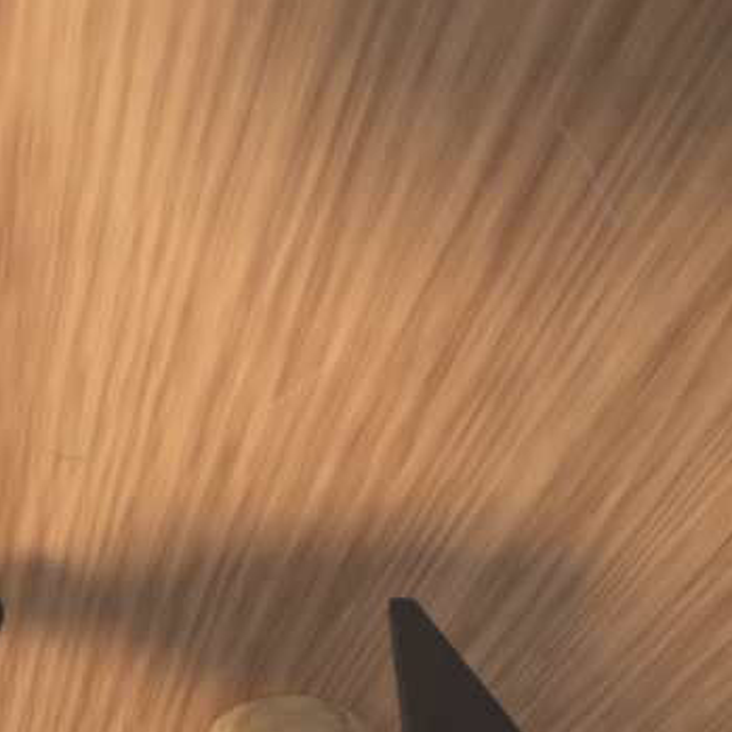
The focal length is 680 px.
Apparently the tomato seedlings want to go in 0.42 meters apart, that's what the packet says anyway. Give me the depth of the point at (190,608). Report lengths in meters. 0.126
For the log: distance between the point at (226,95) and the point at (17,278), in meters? 0.037
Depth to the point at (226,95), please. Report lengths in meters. 0.075
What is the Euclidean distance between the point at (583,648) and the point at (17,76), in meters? 0.143
